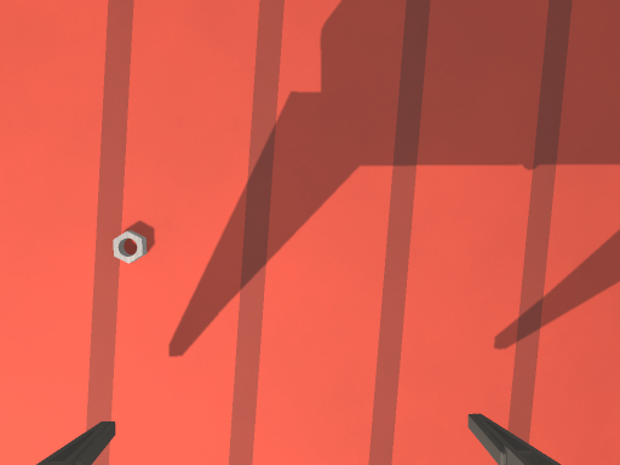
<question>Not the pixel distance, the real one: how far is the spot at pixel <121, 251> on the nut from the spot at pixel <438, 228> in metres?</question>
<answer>0.112 m</answer>
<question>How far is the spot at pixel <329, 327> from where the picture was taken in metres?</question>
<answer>0.164 m</answer>
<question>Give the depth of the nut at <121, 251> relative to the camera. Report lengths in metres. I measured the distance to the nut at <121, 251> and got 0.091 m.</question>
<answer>0.091 m</answer>
